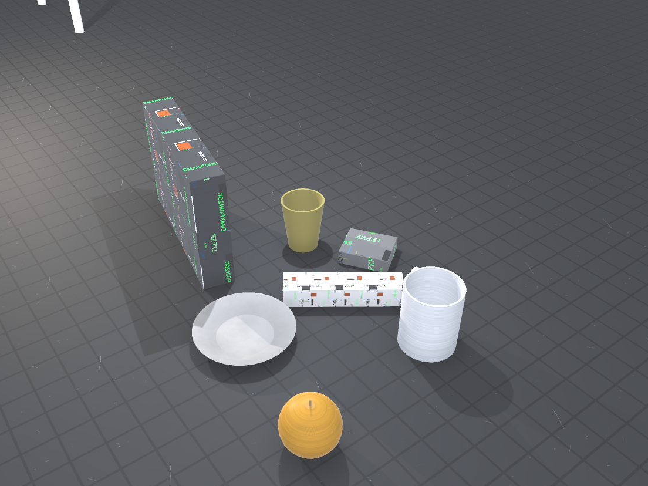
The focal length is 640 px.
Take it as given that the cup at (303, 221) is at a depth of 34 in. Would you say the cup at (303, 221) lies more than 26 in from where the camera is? yep
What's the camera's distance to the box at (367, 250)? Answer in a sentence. The range from the camera to the box at (367, 250) is 34.4 in.
